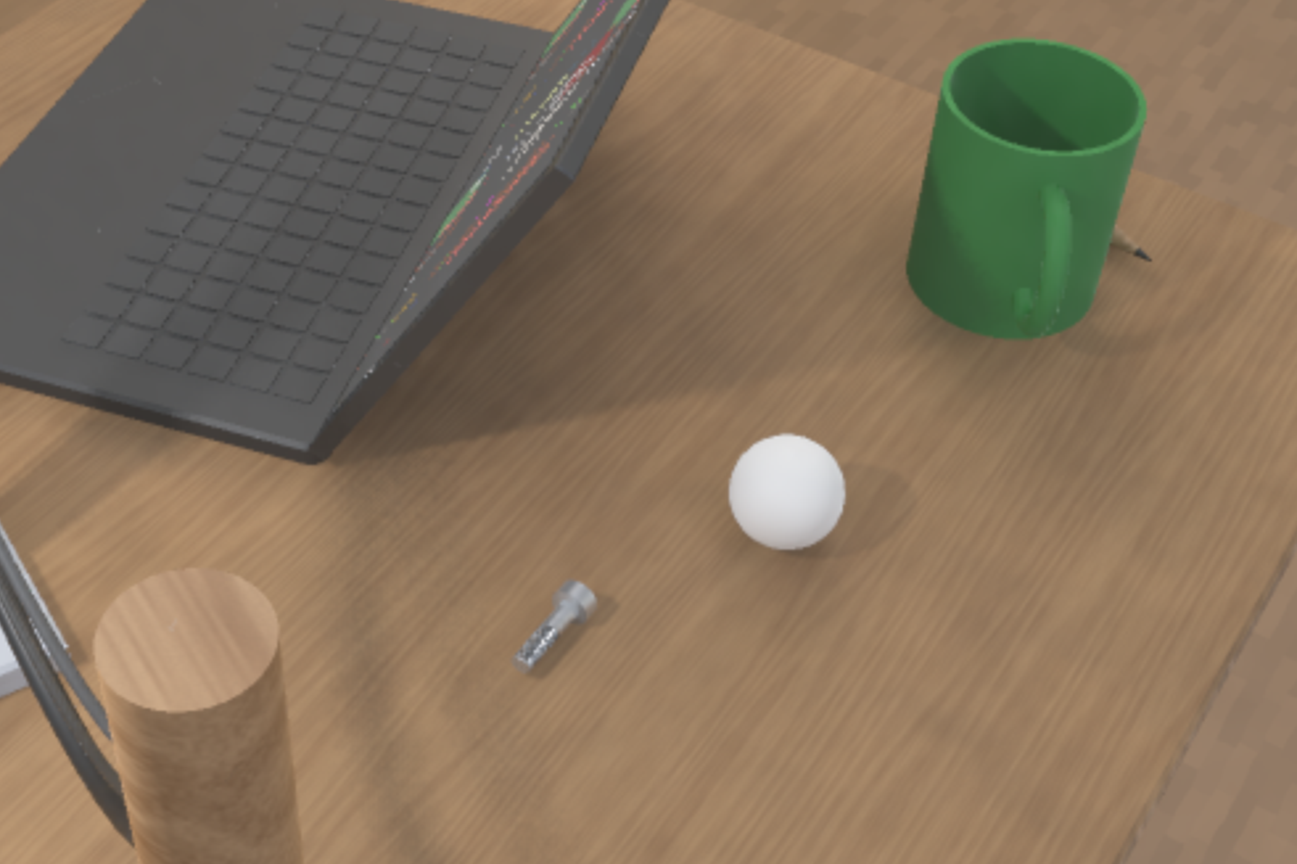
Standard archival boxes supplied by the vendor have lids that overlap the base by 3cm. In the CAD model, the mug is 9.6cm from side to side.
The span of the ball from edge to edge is 5.1cm.
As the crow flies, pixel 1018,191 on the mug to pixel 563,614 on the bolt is 30.9cm.
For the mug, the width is 9.6cm.
